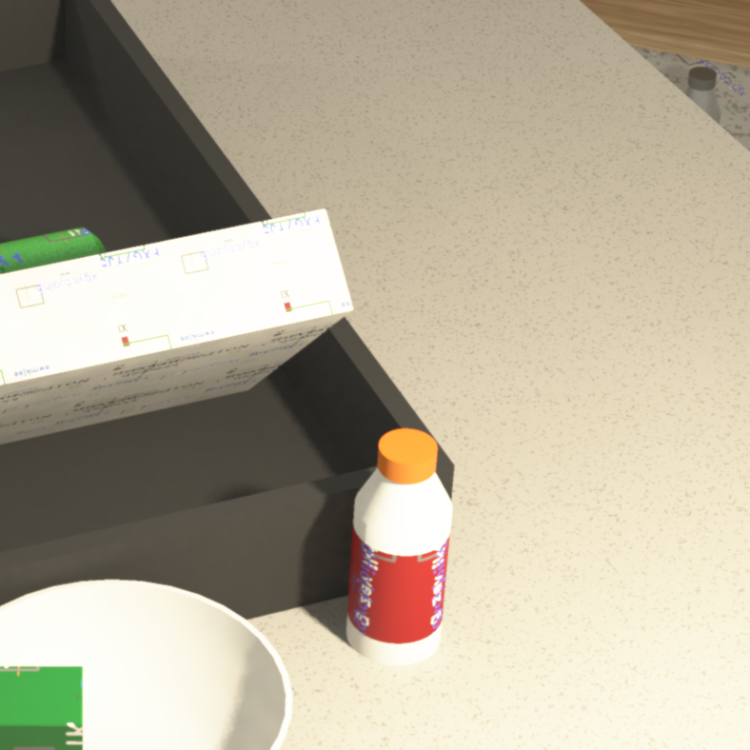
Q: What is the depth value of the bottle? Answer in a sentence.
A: That's 1.61 m.
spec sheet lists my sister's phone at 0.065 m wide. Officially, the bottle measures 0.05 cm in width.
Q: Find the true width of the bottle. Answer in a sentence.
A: 0.05 cm can't be right. It looks like about 0.05 m.
